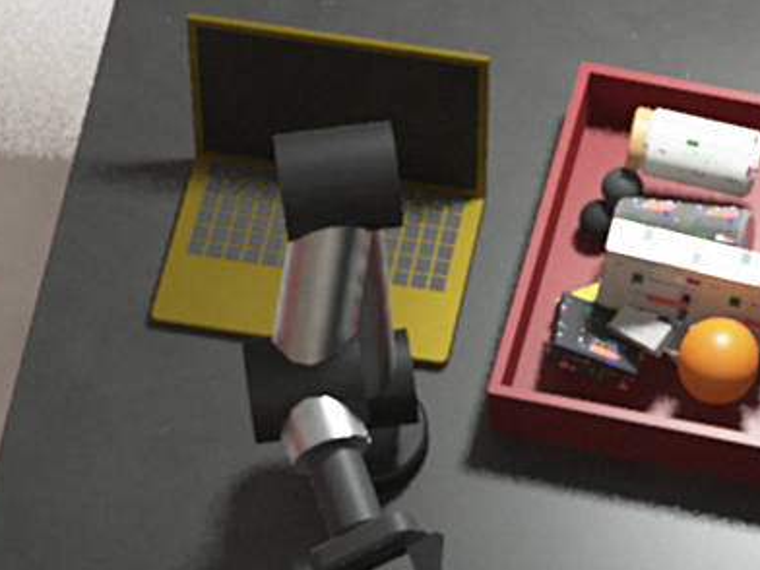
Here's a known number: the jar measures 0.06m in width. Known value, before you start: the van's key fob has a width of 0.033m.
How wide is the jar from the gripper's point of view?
From what you told me, 0.06m.
